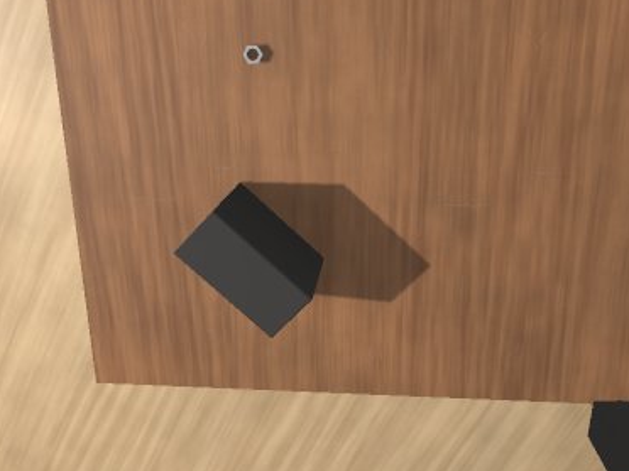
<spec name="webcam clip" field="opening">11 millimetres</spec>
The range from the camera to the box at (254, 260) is 306 millimetres.
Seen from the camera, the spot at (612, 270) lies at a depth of 344 millimetres.
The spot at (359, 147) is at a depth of 338 millimetres.
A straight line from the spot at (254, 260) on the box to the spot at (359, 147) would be 90 millimetres long.
